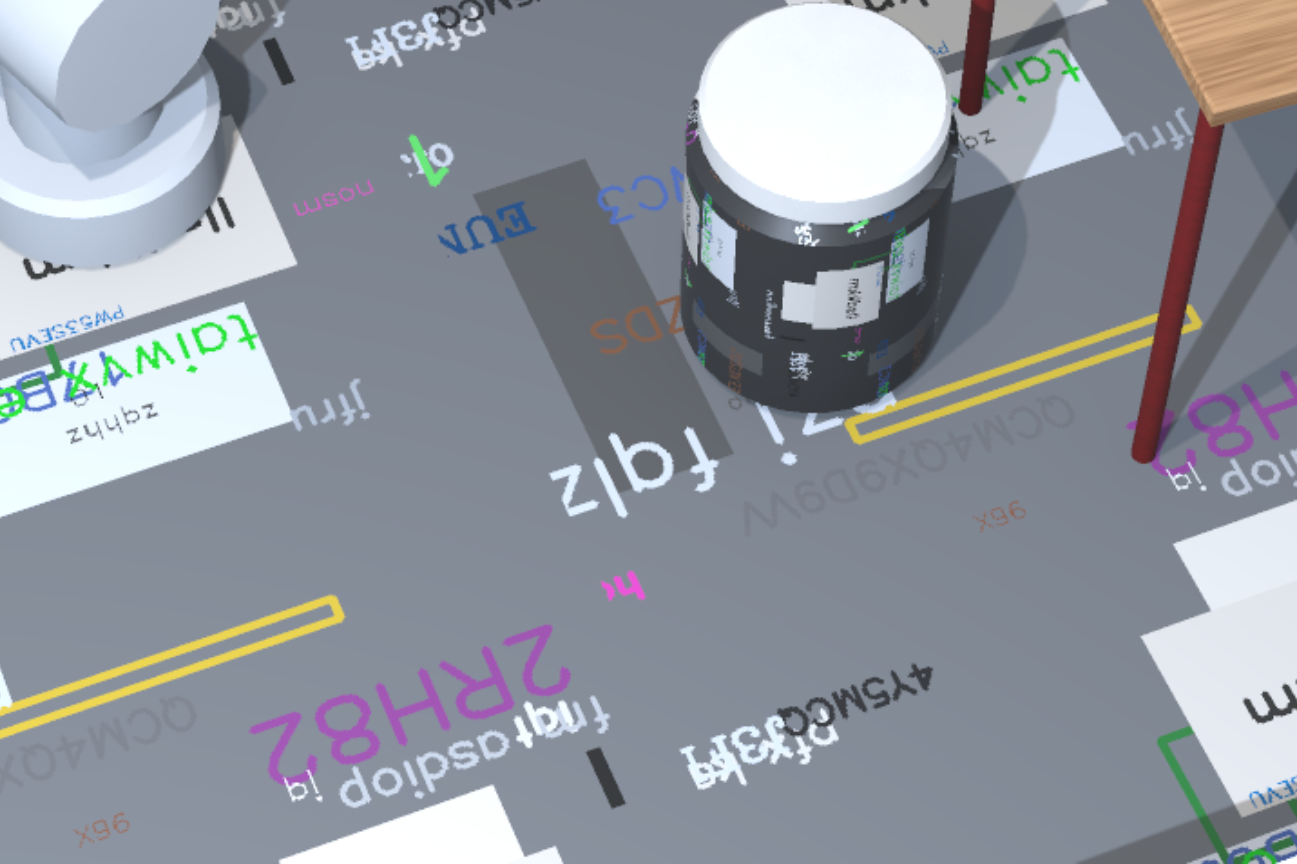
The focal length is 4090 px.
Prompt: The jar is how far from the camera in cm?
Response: ~123 centimetres.

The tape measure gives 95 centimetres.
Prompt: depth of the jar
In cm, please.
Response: 95 centimetres.

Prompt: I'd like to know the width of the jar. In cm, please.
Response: ~6 centimetres.

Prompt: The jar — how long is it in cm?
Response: ~10 centimetres.

